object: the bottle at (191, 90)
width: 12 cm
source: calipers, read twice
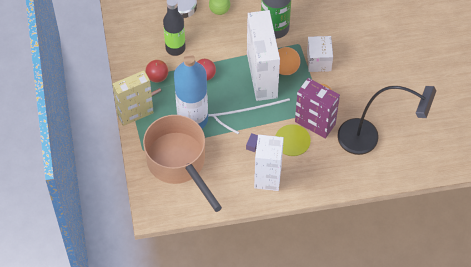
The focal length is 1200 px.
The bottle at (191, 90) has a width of 12 cm.
